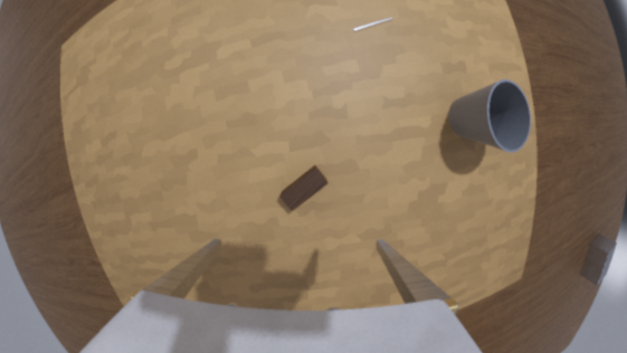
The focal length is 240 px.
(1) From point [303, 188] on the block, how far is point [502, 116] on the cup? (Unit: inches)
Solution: I'd say 11.8 in.
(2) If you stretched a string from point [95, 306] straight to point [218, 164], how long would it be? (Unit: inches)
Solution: It's about 89.7 in.
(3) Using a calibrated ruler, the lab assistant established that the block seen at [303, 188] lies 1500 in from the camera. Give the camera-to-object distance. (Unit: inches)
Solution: That 1500 in doesn't fit this picture. I'd estimate 11.4 in.
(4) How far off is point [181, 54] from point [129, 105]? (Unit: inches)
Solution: Around 4.9 in.
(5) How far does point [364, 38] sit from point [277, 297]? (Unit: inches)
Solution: Around 16.6 in, point to point.
